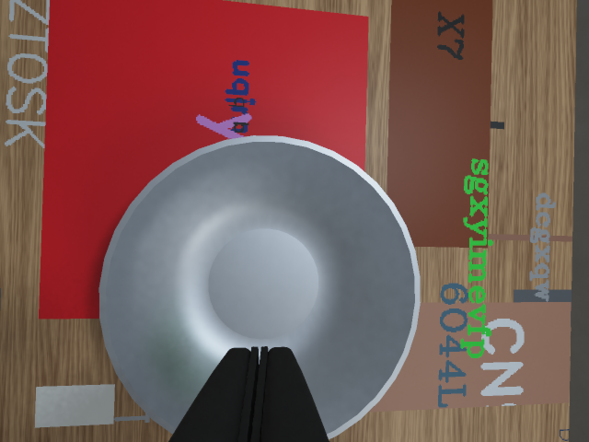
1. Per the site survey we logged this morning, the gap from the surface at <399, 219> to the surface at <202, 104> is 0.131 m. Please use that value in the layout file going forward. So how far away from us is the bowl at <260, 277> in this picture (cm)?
22.3 cm.
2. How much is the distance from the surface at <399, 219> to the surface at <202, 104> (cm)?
13.1 cm.
